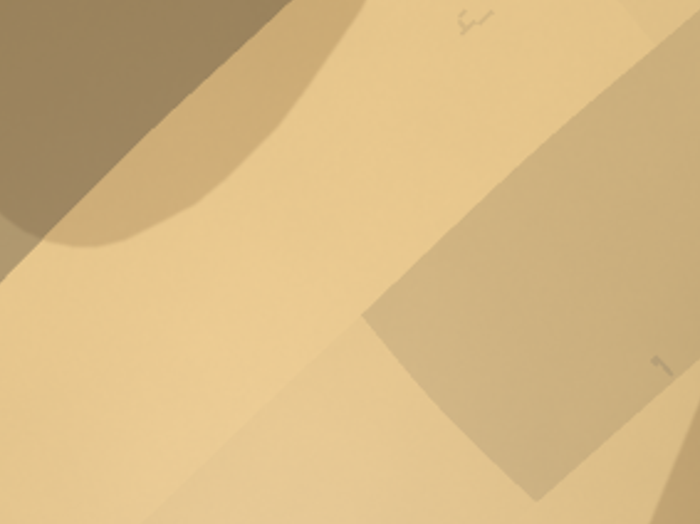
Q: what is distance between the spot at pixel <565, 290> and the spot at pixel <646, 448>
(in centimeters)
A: My estimate is 2.5 cm.
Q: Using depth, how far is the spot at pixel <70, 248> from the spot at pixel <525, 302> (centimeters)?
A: They're about 5.9 cm apart.
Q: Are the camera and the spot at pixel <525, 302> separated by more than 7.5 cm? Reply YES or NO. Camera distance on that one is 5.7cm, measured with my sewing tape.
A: NO
